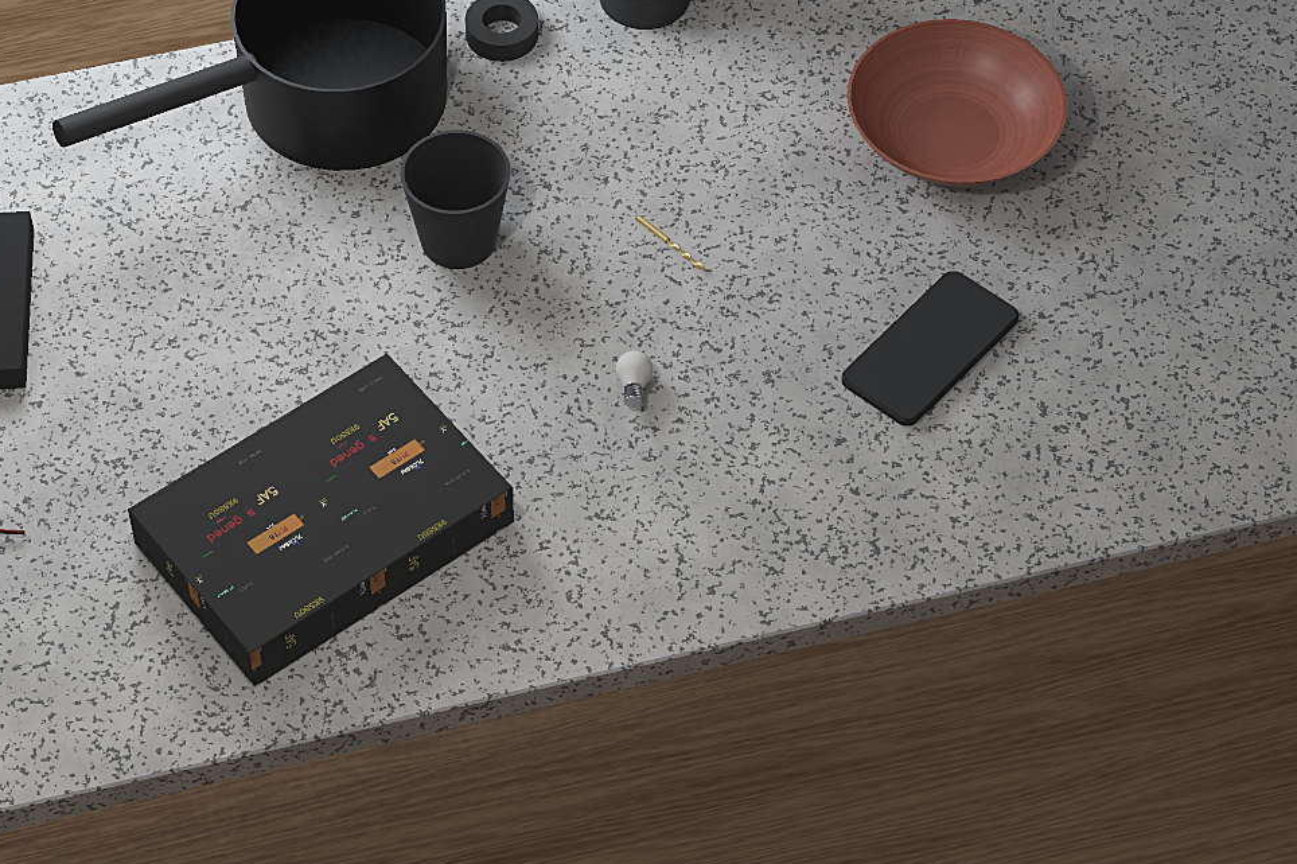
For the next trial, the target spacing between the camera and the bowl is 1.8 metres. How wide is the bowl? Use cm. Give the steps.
Distance from the camera: about 239.4 cm
Edge pixels: (848, 102), (1067, 102)
Size in pixels = 1067 - 848 = 219 px
Focal length: about 3010 px
True size = distance from the camera * size in pixels / focal length = 239.4 * 219 / 3010 = 17.4 cm
